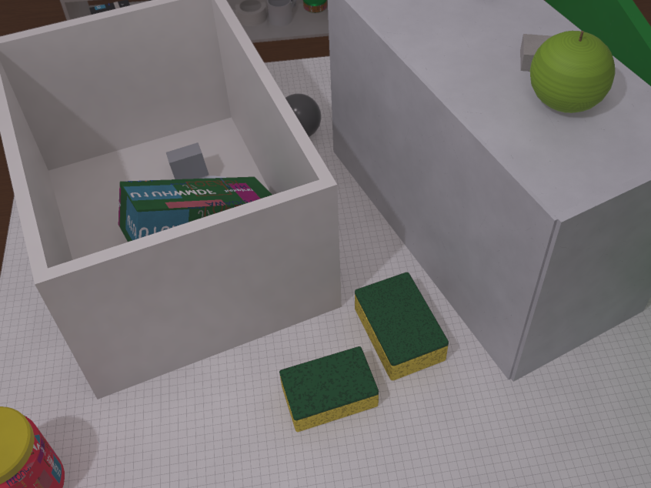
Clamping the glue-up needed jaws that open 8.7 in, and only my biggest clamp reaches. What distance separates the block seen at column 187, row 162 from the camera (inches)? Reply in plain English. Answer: The camera sees the block seen at column 187, row 162 at a depth of 40.9 in.
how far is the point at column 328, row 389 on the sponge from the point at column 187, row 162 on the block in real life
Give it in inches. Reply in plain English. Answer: Between the point at column 187, row 162 on the block and the point at column 328, row 389 on the sponge, the distance is 15.1 in.
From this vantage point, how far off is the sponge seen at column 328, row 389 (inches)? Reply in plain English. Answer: The sponge seen at column 328, row 389 has a depth from the camera of 33.1 in.
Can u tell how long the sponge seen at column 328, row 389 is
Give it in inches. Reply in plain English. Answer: The true length of the sponge seen at column 328, row 389, not its pixel size, is 3.9 in.
